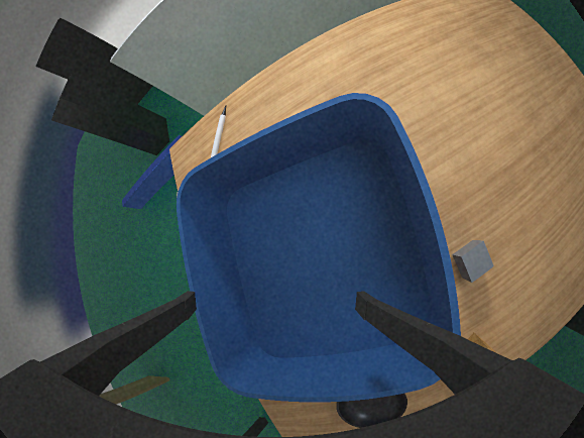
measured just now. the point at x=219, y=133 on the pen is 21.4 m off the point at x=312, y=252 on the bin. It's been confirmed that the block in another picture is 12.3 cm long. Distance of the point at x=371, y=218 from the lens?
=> 21.6 cm
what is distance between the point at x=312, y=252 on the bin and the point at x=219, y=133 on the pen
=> About 21.4 cm, going by the photo. Is 21.4 m a typo?
